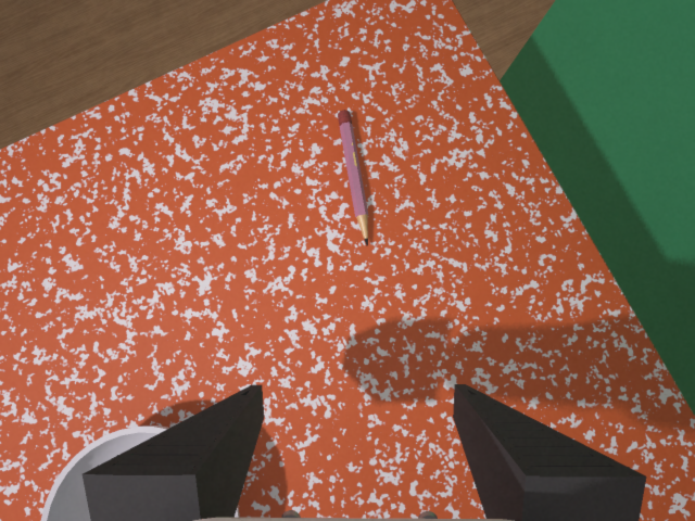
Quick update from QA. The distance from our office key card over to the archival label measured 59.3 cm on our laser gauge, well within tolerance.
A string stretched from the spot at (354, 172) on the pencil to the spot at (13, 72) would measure 150 cm.
